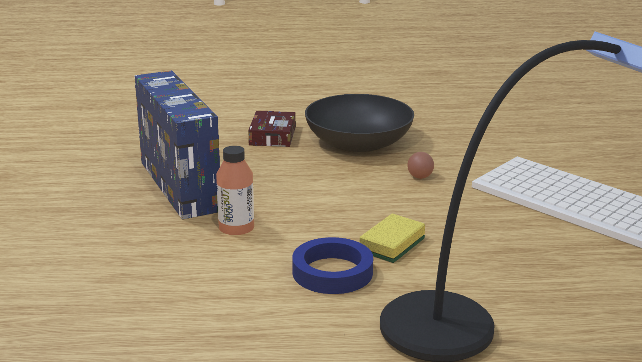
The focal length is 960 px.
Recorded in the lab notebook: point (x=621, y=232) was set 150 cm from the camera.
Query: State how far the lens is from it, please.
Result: 150 cm
